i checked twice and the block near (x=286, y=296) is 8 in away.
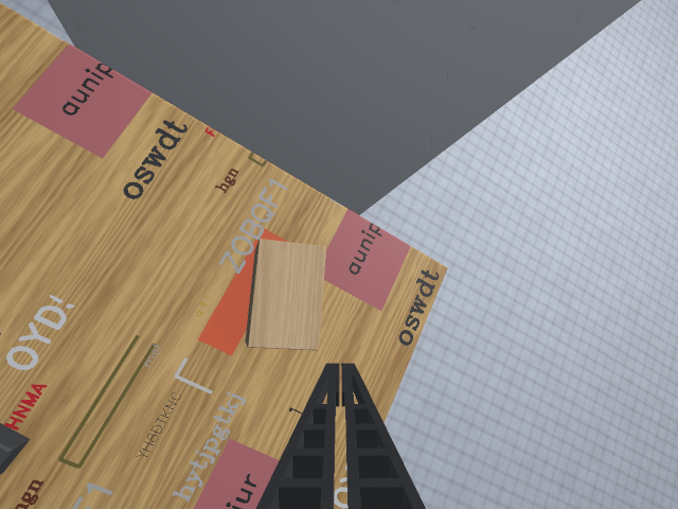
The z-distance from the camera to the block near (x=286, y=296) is 8 in.
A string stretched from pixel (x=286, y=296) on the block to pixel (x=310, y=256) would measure 1 in.
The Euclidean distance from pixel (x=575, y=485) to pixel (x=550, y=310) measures 24 in.
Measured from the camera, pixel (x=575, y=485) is 52 in away.
